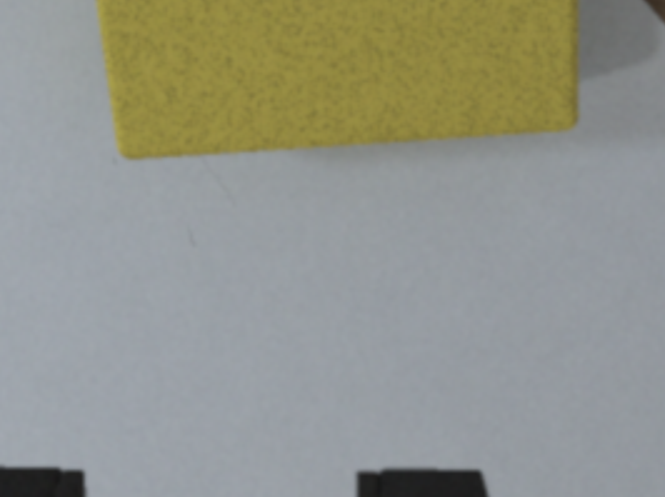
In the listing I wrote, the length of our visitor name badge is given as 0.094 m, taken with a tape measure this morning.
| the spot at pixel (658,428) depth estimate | 0.379 m |
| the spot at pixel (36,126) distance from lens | 0.349 m |
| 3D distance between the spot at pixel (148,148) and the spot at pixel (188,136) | 0.01 m |
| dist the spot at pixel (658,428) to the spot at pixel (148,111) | 0.173 m |
